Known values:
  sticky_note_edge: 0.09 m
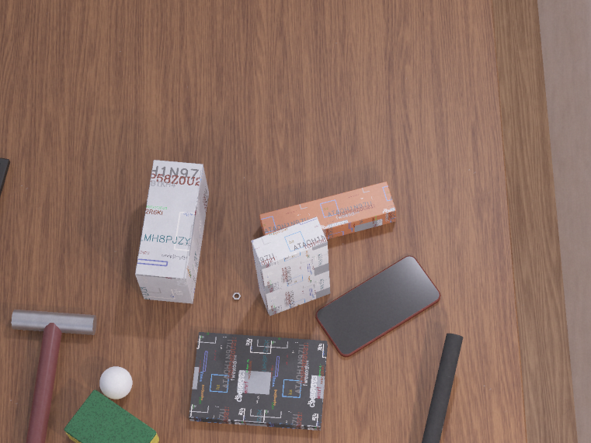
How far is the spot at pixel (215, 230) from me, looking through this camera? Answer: Roughly 2.23 m.
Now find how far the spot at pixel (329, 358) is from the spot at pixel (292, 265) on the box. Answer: Roughly 0.17 m.
